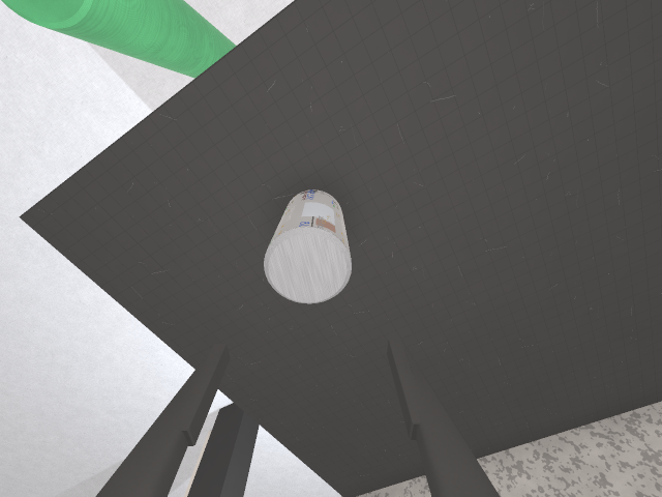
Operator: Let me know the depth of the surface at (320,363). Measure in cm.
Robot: approximately 40.7 centimeters
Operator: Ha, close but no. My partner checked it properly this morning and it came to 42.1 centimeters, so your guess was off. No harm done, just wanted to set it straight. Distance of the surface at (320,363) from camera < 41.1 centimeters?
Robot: no
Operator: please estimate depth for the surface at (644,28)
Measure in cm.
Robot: approximately 24.4 centimeters
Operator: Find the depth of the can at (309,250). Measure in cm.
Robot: approximately 19.5 centimeters
